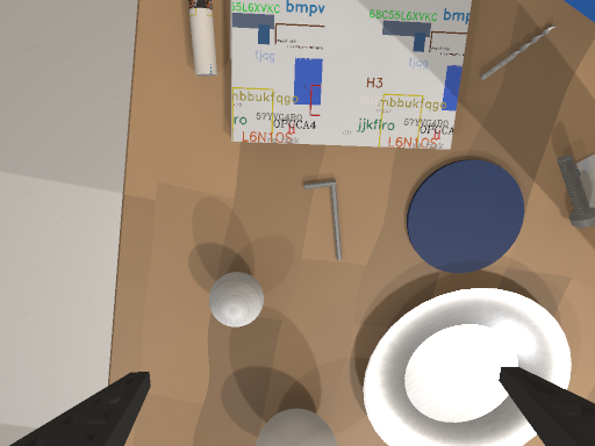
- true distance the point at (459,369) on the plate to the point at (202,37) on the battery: 0.323 meters
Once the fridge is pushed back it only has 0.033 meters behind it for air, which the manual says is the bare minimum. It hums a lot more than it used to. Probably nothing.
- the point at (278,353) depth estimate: 0.328 meters
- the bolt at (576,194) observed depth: 0.286 meters
